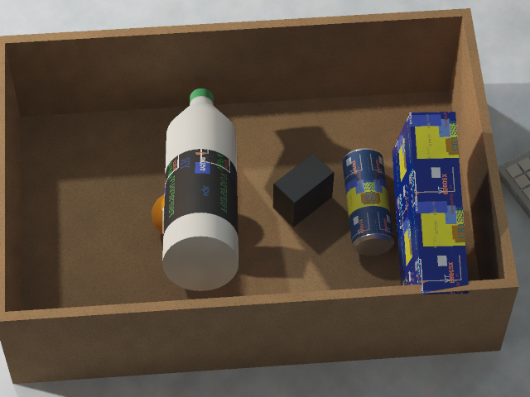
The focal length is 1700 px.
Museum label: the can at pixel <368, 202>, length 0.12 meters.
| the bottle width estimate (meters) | 0.07 |
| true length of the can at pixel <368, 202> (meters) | 0.12 |
